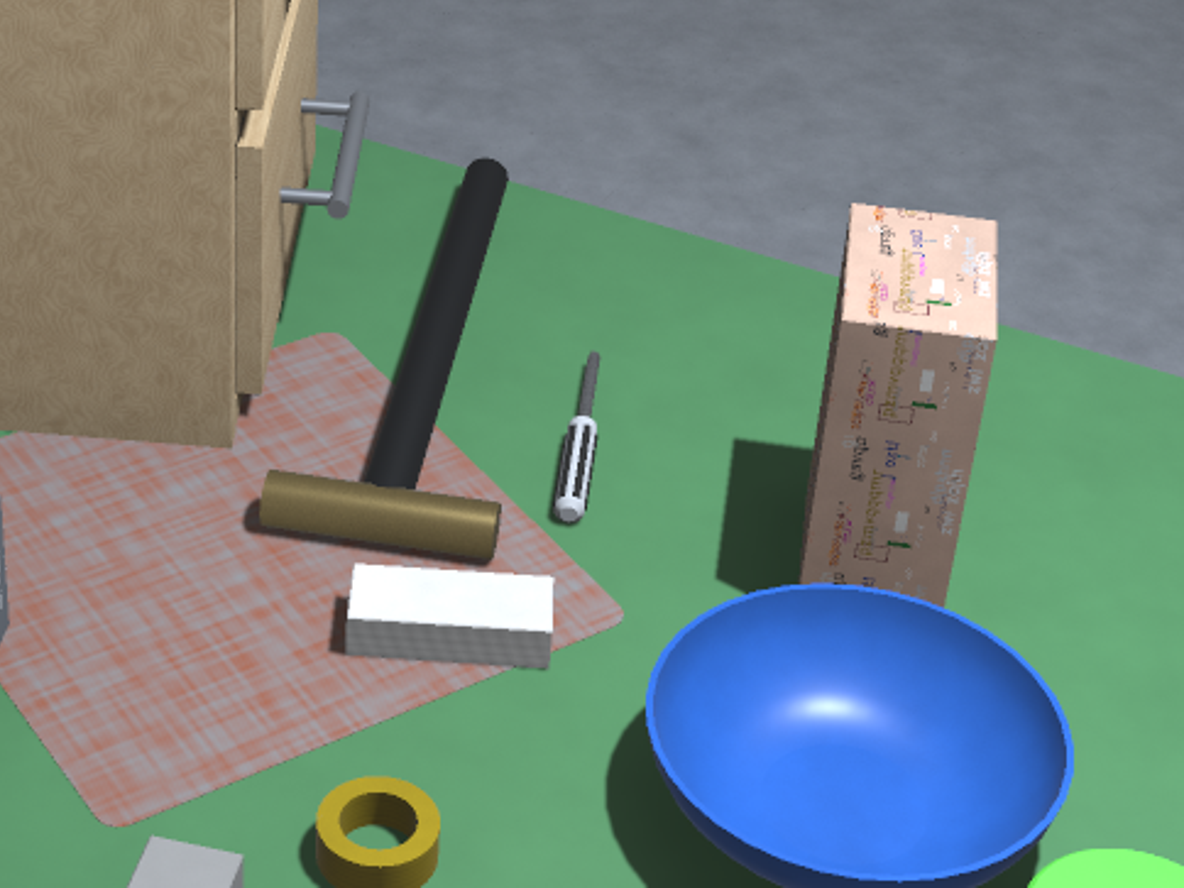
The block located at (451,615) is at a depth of 116.6 centimeters.
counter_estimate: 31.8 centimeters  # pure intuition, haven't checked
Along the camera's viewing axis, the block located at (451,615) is 116.6 centimeters out.
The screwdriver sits 127.8 centimeters from the camera.
